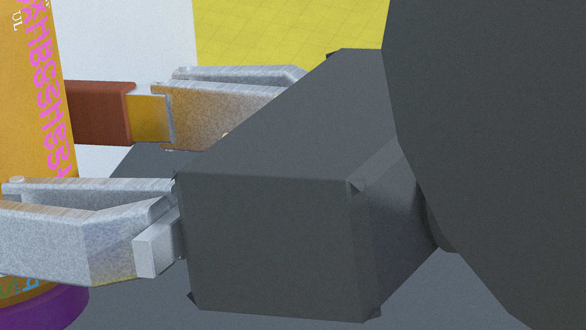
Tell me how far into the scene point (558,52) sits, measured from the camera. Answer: 386 mm
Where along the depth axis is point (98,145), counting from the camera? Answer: 1030 mm
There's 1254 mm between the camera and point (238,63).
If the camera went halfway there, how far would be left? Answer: 627 mm
